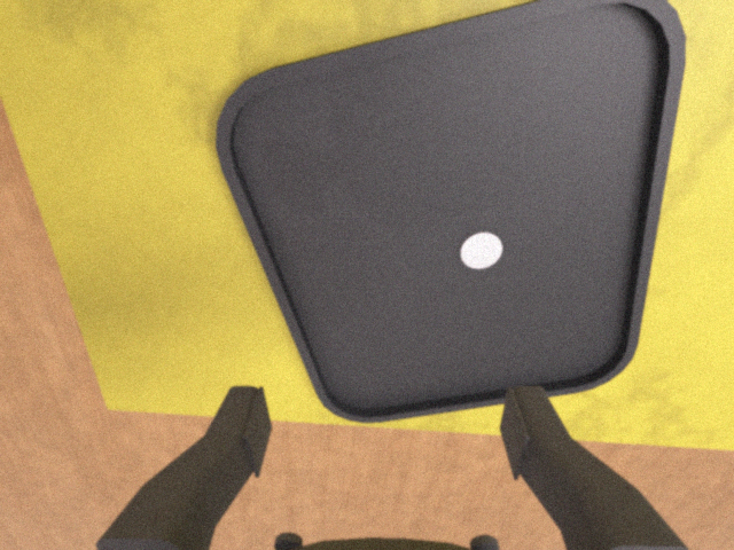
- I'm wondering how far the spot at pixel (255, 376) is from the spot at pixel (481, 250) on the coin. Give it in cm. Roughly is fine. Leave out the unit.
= 17
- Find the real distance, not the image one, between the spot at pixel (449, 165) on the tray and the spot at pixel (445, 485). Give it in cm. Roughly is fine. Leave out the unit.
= 161
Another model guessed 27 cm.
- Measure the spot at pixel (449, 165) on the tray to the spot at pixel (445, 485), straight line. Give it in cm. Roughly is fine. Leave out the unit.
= 161
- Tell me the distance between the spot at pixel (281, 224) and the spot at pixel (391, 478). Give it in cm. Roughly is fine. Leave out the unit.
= 153
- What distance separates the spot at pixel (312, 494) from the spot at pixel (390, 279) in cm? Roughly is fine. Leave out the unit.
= 160
